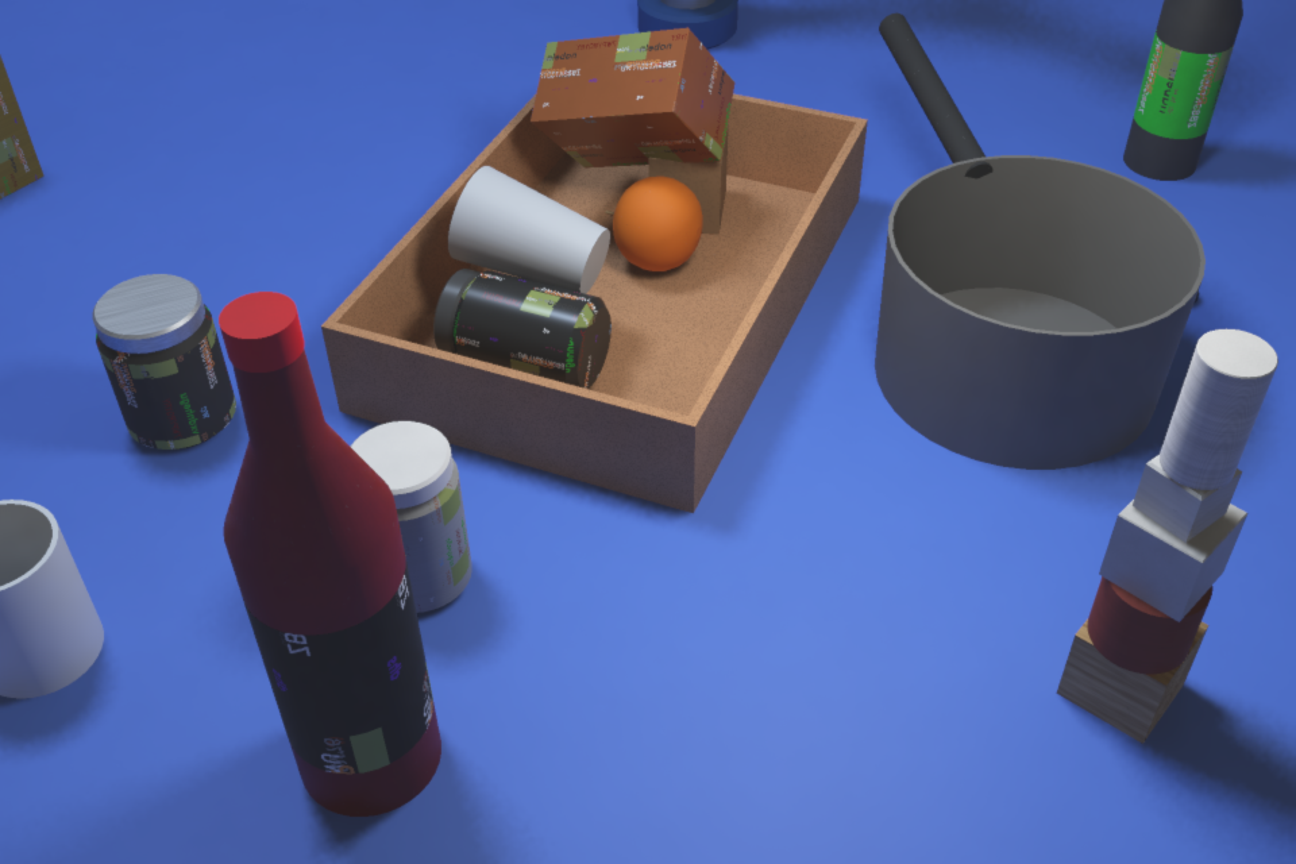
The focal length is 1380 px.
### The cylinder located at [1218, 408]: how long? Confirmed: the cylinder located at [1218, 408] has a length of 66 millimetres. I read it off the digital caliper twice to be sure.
66 millimetres.

